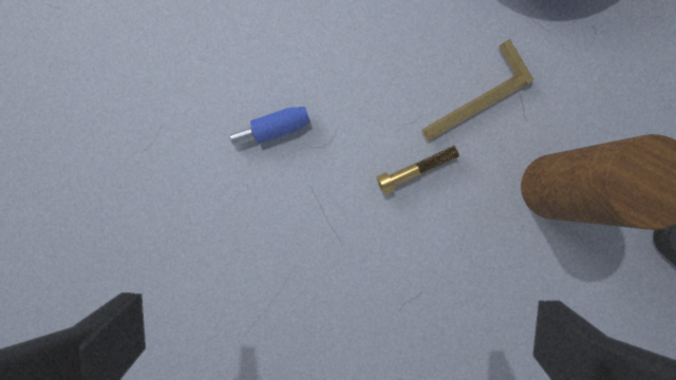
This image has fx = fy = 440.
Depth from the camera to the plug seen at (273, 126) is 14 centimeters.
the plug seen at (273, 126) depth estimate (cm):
14
